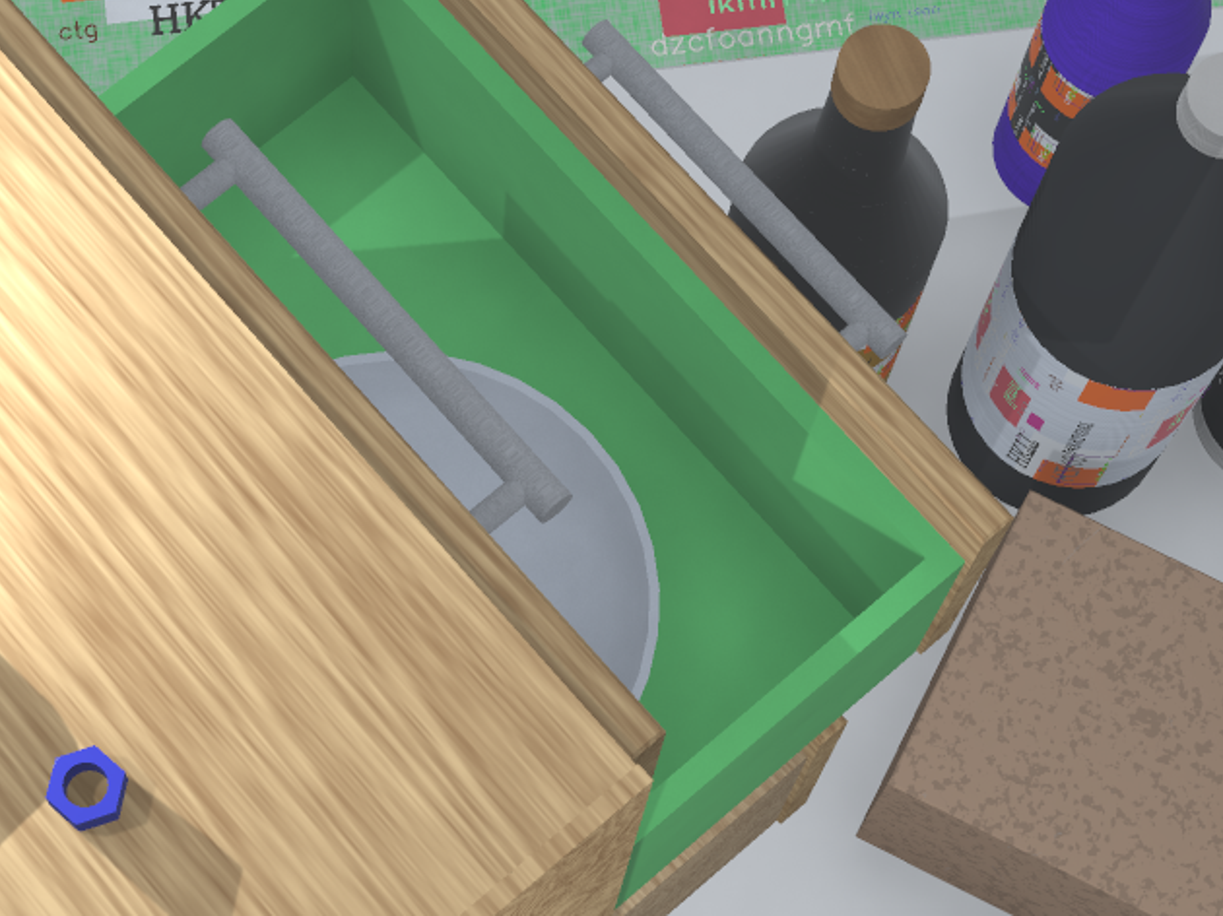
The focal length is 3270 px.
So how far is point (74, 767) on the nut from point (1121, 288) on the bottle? 0.488m.
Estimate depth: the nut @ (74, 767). 0.735m.
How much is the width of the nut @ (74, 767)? 0.018m.
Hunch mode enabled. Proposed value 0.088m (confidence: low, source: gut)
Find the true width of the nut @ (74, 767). 0.018m.
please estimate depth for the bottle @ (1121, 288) 1.092m.
